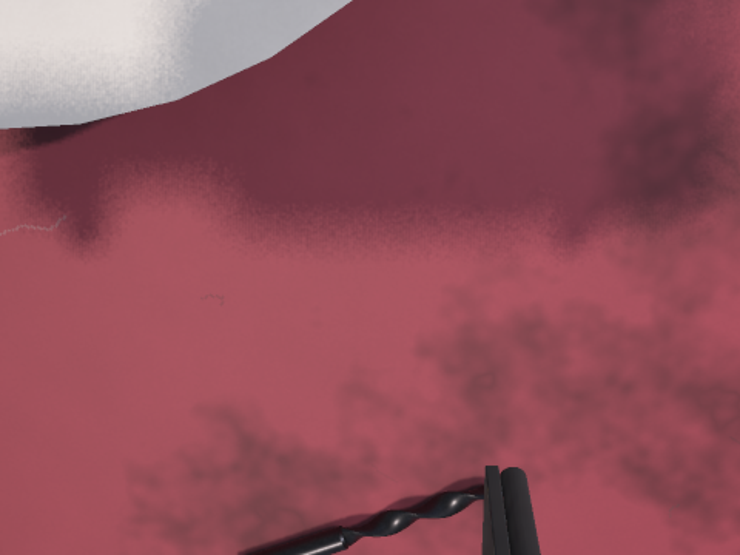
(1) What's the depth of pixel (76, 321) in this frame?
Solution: roughly 18.6 cm
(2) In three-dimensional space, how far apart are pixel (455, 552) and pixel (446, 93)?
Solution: roughly 10.3 cm
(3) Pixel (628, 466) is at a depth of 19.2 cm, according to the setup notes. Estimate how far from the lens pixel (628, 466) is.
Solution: 19.2 cm
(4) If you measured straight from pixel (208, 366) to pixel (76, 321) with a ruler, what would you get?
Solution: roughly 2.8 cm
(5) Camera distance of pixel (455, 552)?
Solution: roughly 20.3 cm
